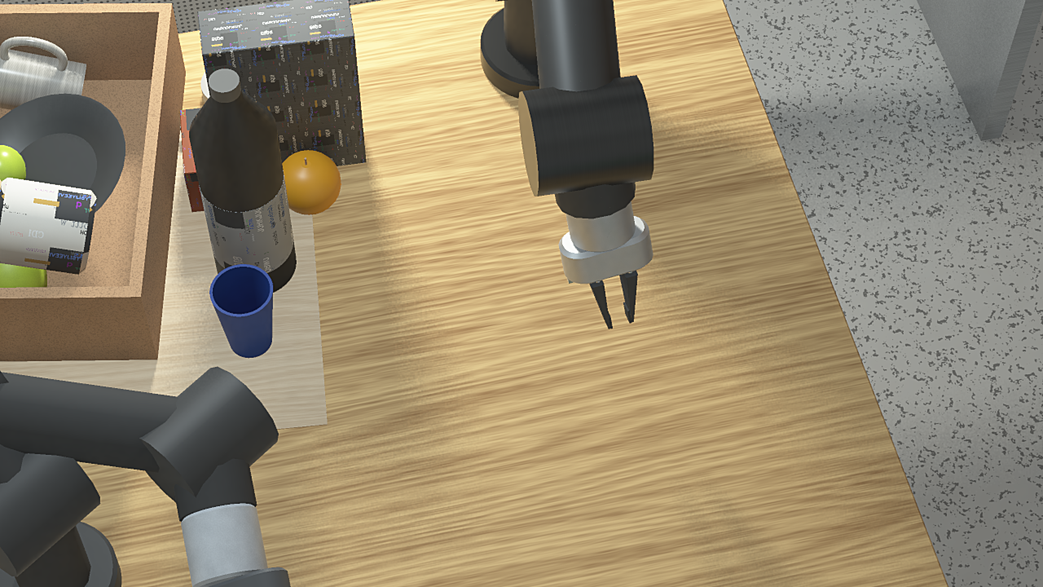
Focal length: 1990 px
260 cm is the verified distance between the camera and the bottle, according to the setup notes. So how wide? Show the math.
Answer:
Depth ≈ 260.0 cm (as stated)
Edge pixels: (199, 190), (282, 173)
Size in the image = √((282 - 199)² + (190 - 173)²) = 85 px
Physical size = depth · size in the image / focal length = 260.0 · 85 / 1990 = 11.1 cm
